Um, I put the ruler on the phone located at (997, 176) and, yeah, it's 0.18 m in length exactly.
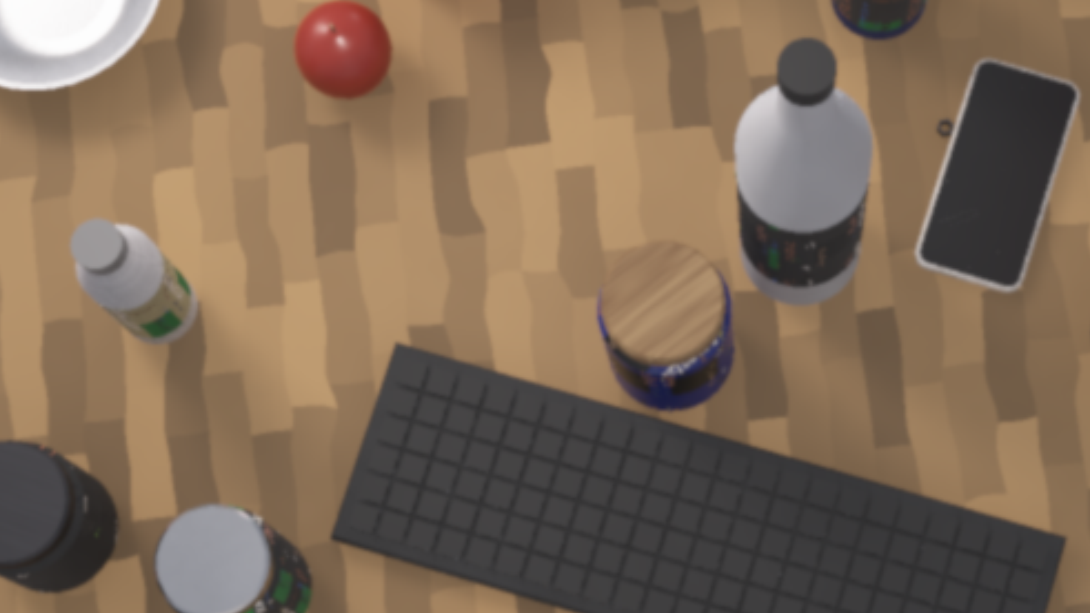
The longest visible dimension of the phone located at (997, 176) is 0.18 m.
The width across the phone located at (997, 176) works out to 0.09 m.
